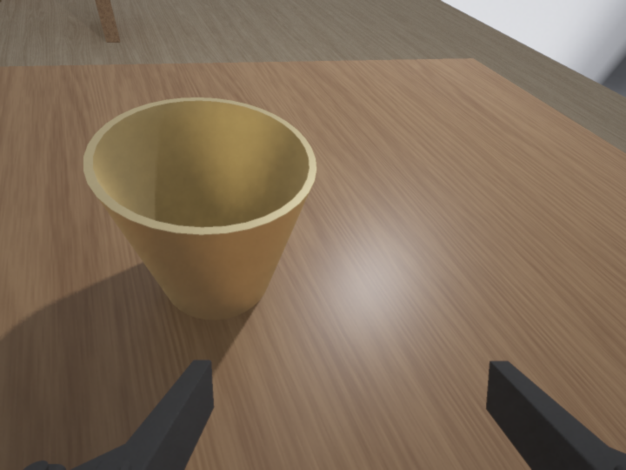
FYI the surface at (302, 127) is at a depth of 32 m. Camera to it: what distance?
Roughly 32 cm. The 32 m figure must have the wrong number or unit.
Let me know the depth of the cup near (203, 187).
about 18.7 cm
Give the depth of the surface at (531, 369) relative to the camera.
about 19.1 cm
